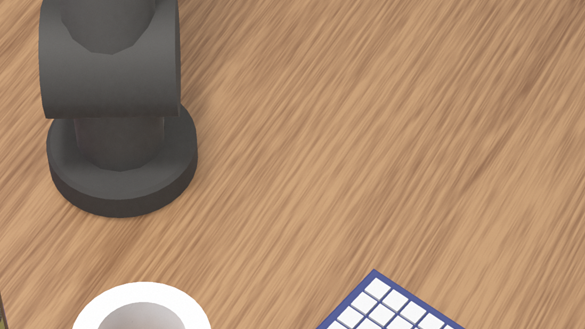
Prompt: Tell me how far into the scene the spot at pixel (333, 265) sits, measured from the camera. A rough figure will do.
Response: About 1.5 meters

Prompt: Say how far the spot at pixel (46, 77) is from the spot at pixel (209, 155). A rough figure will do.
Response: About 0.2 meters

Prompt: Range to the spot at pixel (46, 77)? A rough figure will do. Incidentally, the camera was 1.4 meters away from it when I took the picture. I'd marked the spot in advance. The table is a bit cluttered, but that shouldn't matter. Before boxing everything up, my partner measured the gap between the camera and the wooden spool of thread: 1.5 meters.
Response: 1.4 meters

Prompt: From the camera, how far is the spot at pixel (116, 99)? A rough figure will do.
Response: About 1.4 meters

